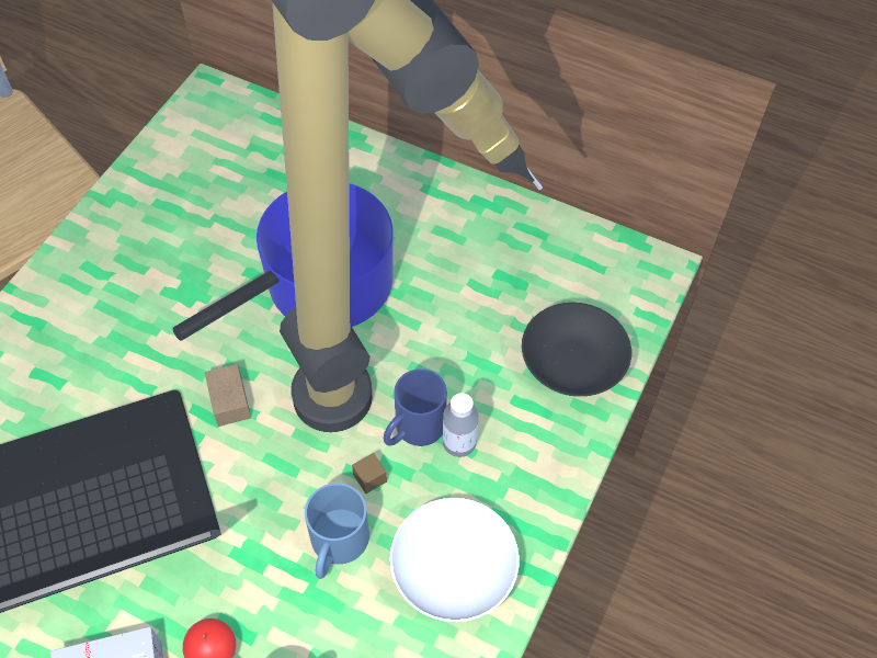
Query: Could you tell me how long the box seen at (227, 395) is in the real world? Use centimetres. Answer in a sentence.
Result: Along its longest axis, the box seen at (227, 395) measures 8 cm.
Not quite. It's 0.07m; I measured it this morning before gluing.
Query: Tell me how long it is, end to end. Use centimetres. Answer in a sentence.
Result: The span of the box seen at (227, 395) along its longest direction is 7 cm.
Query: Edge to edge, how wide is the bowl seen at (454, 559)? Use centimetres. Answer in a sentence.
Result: The bowl seen at (454, 559) measures 15 cm across.
